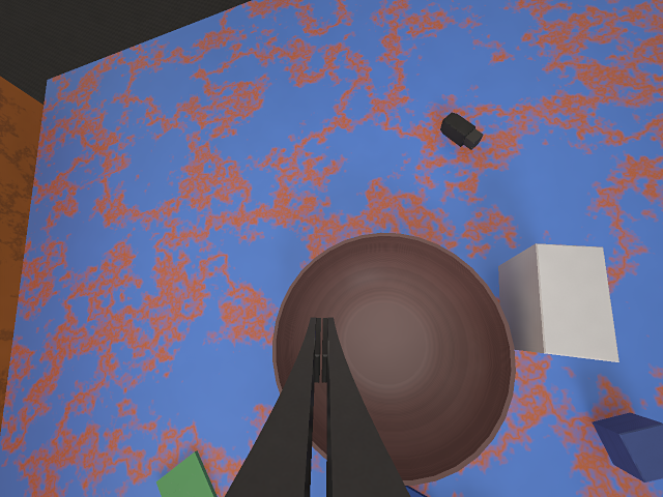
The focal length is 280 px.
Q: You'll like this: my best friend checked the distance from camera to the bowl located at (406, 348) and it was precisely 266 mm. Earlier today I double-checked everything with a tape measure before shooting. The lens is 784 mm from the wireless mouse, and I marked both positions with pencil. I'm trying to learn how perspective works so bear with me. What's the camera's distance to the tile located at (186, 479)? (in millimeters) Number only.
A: 269
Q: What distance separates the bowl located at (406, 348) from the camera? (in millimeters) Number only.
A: 266
